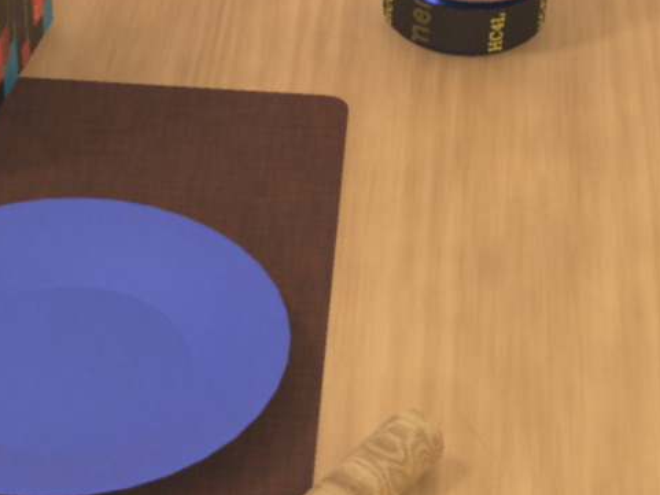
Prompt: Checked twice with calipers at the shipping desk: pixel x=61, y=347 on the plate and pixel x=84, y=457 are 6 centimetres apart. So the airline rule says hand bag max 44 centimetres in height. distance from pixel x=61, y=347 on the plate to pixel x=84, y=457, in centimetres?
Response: 6 centimetres

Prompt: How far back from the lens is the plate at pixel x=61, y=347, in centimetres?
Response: about 75 centimetres

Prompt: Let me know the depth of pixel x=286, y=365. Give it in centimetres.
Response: about 72 centimetres

